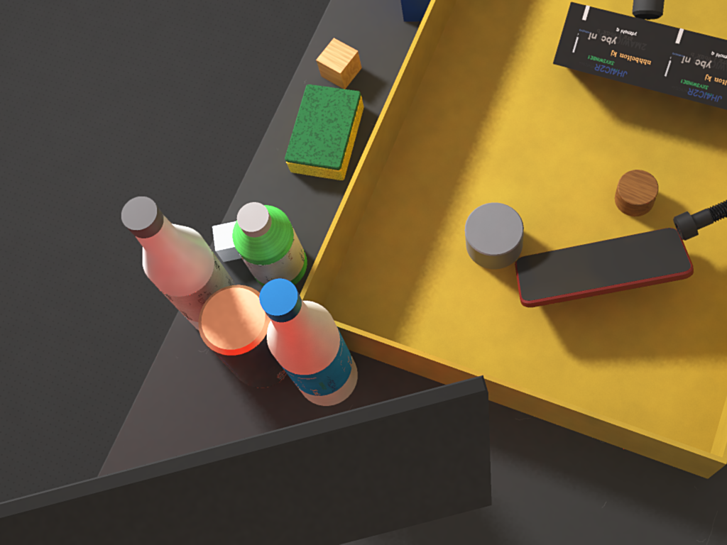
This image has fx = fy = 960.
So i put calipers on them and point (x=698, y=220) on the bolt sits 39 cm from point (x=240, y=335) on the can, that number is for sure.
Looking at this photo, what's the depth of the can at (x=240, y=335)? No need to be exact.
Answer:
75 cm.
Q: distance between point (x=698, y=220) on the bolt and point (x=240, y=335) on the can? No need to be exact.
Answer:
39 cm.
